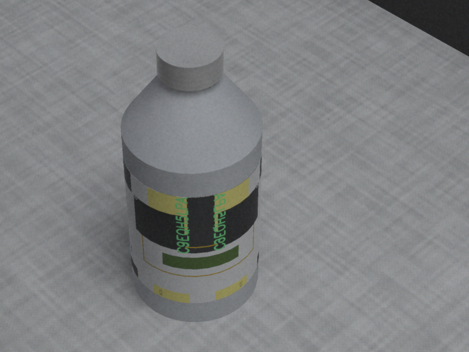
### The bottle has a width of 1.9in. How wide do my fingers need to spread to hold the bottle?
1.9in

